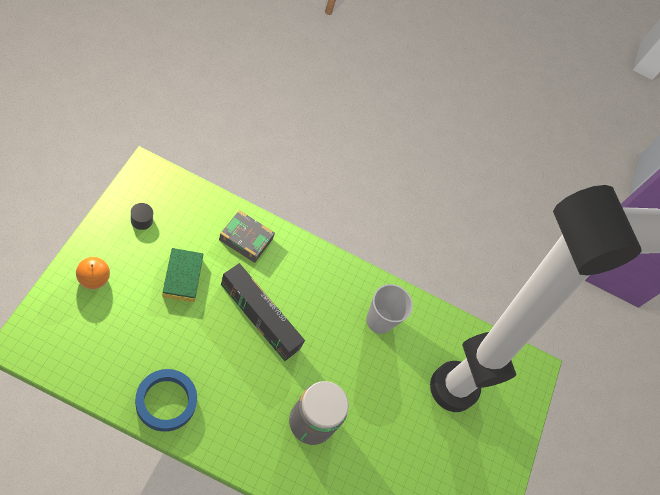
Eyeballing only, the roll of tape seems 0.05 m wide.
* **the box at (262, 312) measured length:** 0.2 m
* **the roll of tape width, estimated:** 0.1 m
